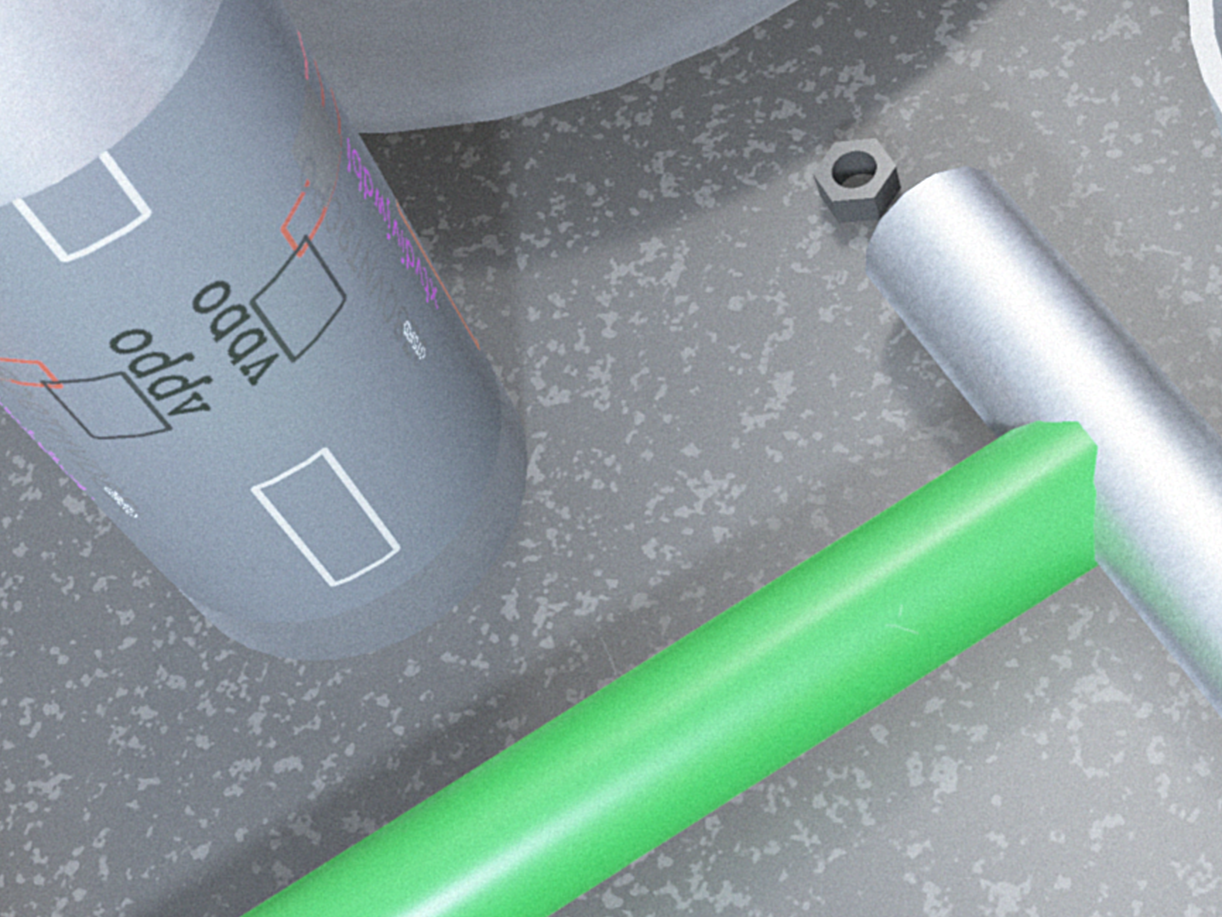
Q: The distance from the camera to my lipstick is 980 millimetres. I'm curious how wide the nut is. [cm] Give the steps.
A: Distance ≈ 39.2 cm
Edge pixels: (819, 190), (895, 171)
Span in the image = sqrt((895 - 819)^2 + (190 - 171)^2) = 78 px
Focal length ≈ 2230 px
Physical span = distance * span in the image / focal length = 39.2 * 78 / 2230 = 1.4 cm
